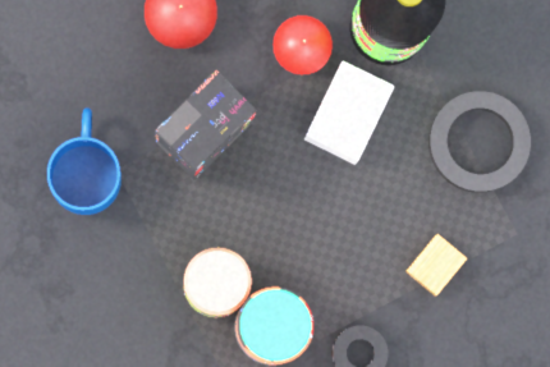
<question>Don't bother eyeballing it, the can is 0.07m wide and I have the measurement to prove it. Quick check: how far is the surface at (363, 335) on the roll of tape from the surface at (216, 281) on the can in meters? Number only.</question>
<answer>0.19</answer>
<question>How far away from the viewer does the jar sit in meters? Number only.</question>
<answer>3.06</answer>
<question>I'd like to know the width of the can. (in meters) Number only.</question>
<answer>0.07</answer>
